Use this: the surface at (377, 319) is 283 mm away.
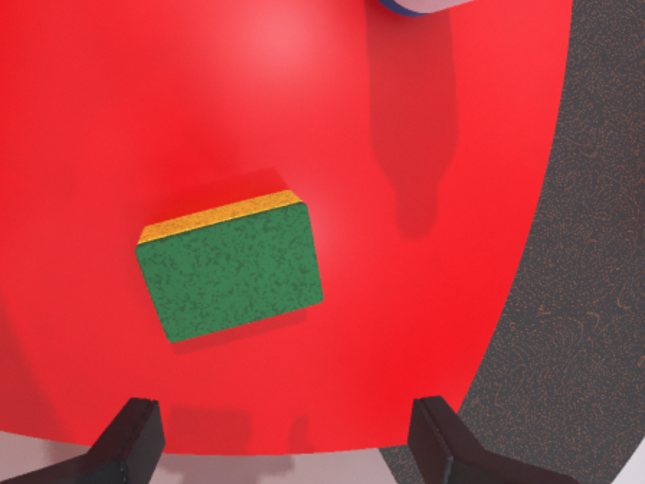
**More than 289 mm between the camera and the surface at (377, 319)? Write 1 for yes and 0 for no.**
0

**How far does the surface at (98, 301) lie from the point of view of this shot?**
218 mm

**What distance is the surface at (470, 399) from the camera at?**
1506 mm

